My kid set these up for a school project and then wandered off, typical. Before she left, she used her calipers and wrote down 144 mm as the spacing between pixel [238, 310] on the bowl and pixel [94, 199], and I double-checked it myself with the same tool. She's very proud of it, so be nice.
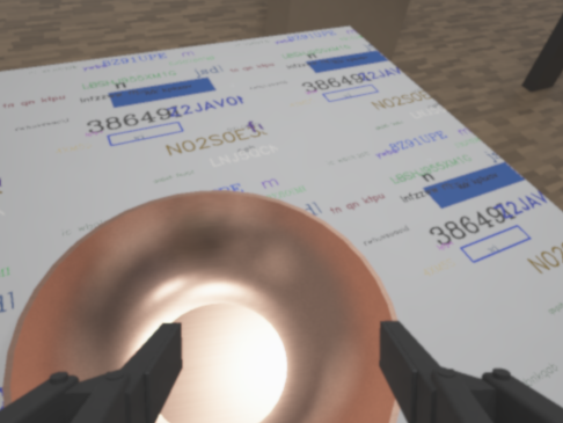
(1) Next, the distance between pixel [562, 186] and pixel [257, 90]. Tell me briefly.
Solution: 1686 mm
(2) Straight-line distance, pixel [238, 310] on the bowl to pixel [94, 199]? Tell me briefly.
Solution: 144 mm, going by the figure you gave.
